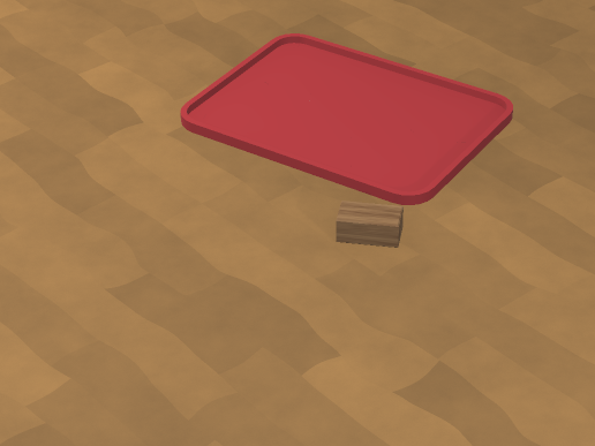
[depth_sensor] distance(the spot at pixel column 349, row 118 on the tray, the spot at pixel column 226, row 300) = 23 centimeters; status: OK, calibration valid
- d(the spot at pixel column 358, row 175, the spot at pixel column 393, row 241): 9 centimeters
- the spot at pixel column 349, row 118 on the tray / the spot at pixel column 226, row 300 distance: 23 centimeters
